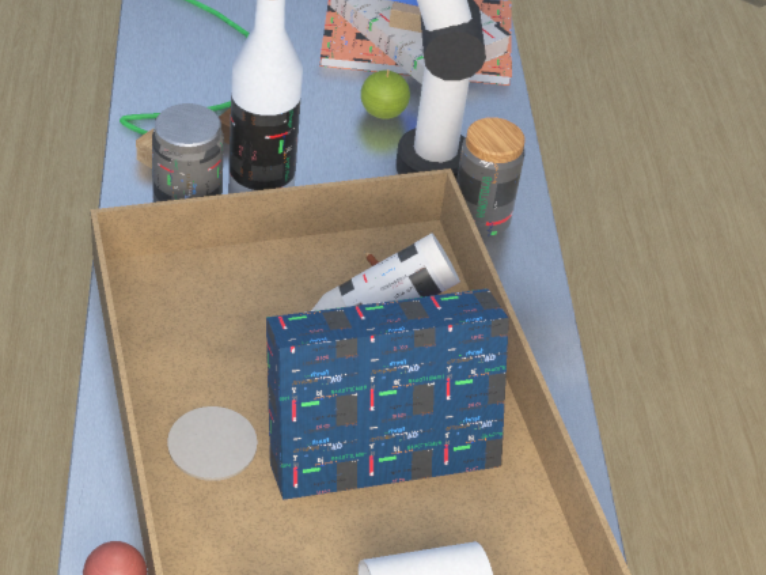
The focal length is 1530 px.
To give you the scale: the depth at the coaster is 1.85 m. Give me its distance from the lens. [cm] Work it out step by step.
Distance = 185.0 cm (from the question)
No estimate is needed, so the answer is 185.0 cm.
